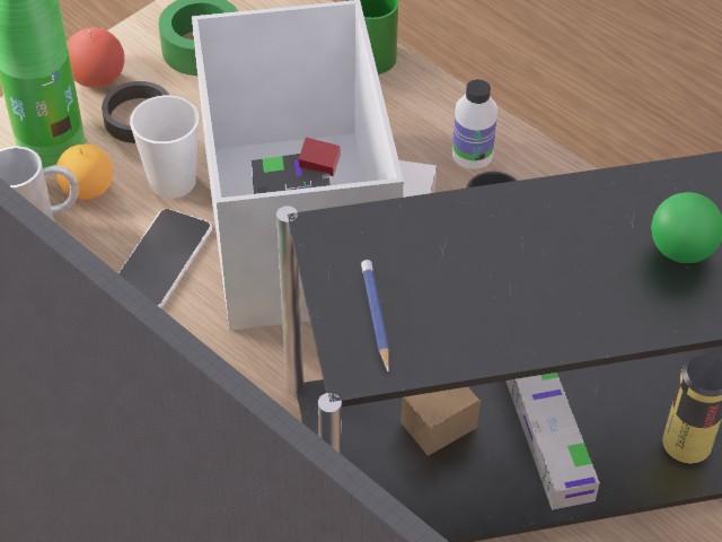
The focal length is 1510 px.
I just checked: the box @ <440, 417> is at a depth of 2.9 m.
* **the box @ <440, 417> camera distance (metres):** 2.9
